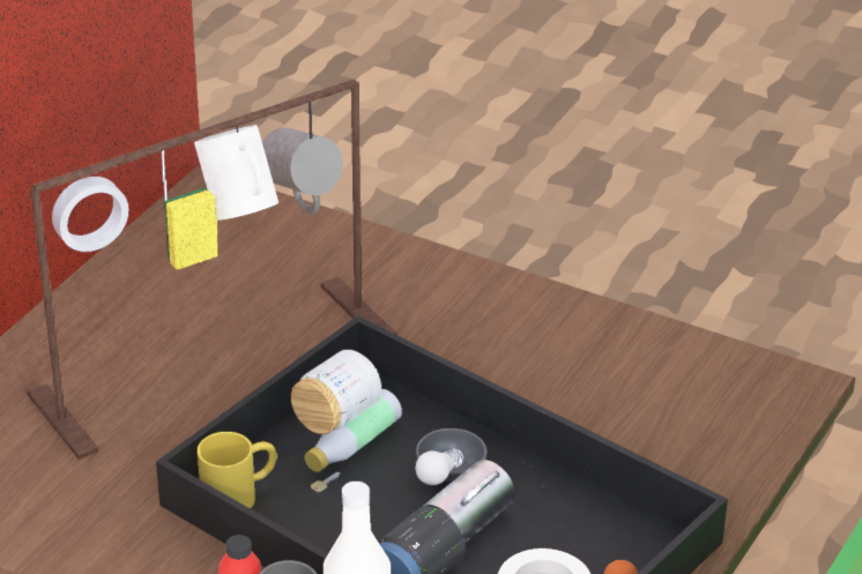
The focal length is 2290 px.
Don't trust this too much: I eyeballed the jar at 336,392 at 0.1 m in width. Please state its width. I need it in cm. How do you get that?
Distance ≈ 296.4 cm
Endpoints: (319, 366), (353, 418)
Size in pixels = √((353 - 319)² + (418 - 366)²) = 62 px
Actual size = distance · size in pixels / focal length = 296.4 · 62 / 2290 = 8.0 cm
